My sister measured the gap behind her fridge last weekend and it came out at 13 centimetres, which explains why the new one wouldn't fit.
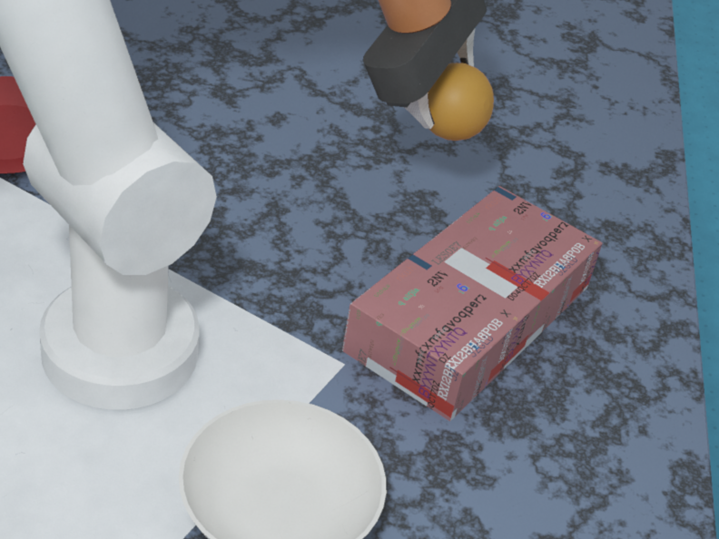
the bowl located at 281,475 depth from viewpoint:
88.7 centimetres
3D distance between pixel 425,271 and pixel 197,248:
21 centimetres
